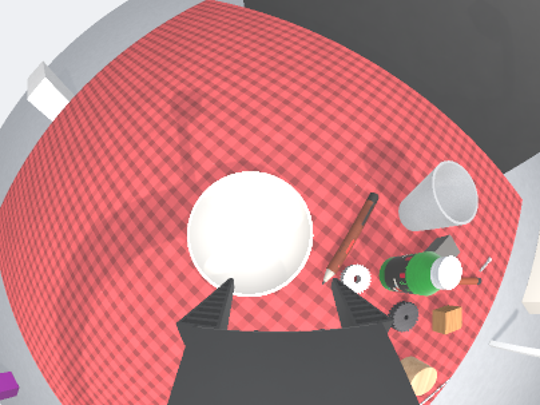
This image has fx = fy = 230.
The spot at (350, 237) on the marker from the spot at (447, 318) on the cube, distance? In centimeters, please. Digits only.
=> 18
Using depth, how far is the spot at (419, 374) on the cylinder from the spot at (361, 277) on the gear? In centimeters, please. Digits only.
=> 15.3
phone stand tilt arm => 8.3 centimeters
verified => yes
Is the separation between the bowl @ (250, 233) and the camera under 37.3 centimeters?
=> yes
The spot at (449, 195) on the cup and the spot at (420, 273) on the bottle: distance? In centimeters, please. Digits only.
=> 12.6
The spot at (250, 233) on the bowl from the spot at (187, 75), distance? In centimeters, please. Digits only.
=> 32.5
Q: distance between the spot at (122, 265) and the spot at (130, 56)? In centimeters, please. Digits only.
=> 49.8
